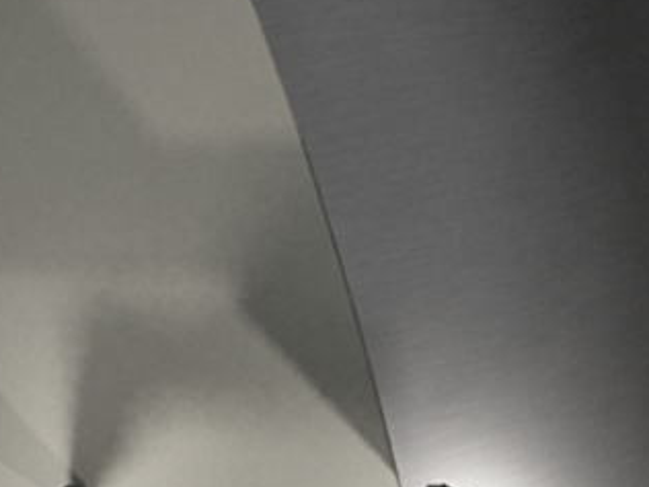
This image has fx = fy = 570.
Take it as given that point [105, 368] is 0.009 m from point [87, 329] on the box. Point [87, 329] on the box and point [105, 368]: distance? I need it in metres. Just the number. 0.009
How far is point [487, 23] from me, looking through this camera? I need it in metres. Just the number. 0.144
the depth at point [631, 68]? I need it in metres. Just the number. 0.152
